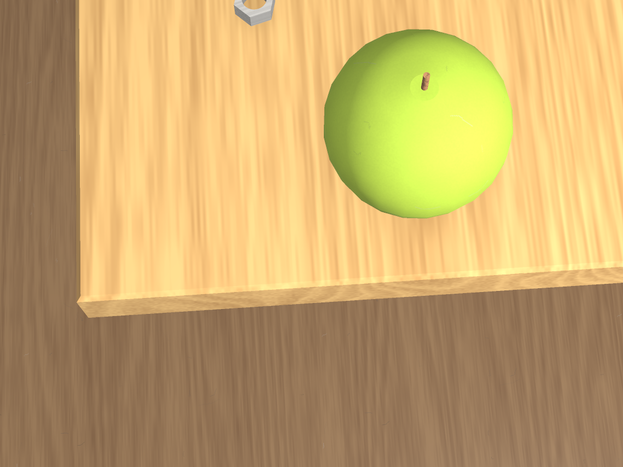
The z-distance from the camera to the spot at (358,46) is 20.3 inches.
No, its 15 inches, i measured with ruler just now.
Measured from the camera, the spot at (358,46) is 15 inches away.
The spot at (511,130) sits 13.3 inches from the camera.
